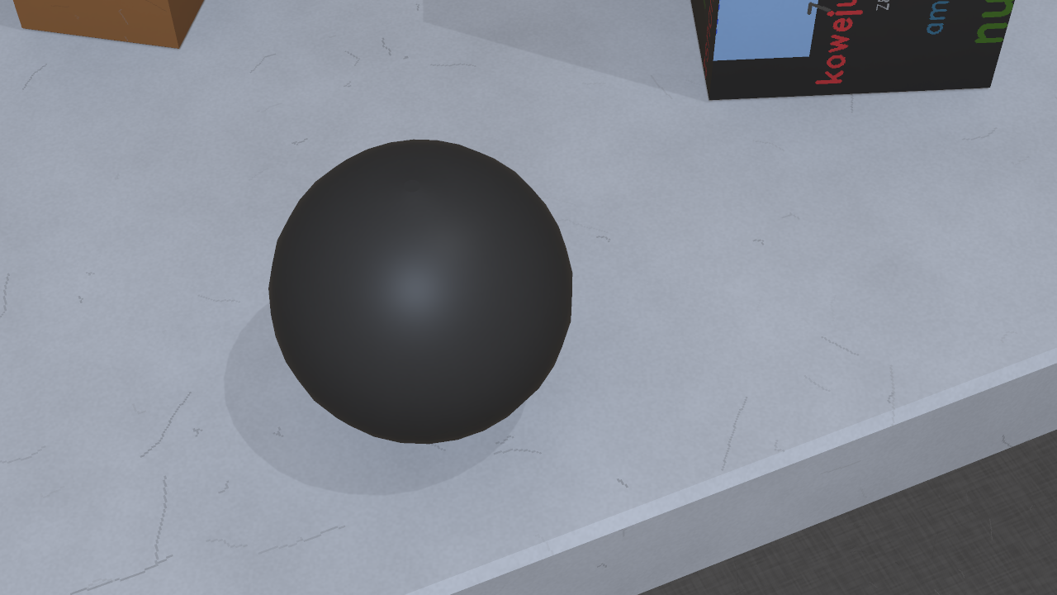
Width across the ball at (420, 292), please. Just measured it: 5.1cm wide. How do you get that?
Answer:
Real size = 5.1 cm (from the question)
Answer: 5.1 cm
